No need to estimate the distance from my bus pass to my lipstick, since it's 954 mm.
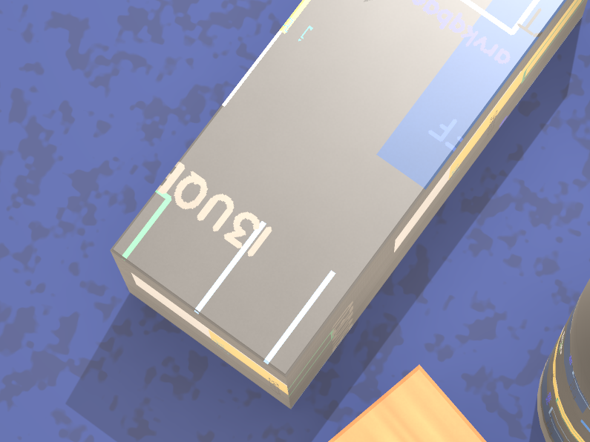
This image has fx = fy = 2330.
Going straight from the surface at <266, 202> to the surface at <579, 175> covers 140 mm.
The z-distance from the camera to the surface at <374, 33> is 808 mm.
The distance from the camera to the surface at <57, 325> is 864 mm.
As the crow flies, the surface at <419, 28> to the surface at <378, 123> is 37 mm.
